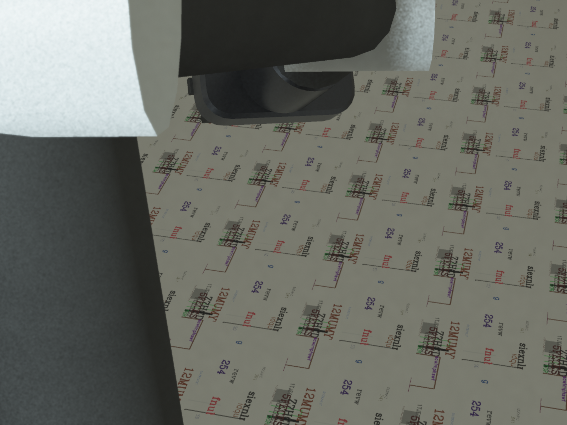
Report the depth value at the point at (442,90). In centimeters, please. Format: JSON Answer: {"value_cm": 276.8}
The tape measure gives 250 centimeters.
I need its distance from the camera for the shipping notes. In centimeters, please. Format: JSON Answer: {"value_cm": 250}
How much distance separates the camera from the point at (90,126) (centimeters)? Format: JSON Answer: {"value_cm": 18.4}
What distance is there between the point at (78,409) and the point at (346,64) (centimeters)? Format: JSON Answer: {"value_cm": 26.8}
